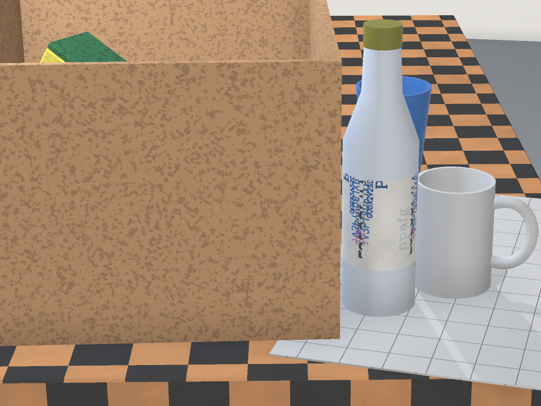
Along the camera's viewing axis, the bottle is 102 cm out.
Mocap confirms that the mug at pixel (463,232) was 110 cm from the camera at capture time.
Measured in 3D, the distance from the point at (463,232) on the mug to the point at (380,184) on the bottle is 10 cm.
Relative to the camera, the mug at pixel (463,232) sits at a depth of 110 cm.
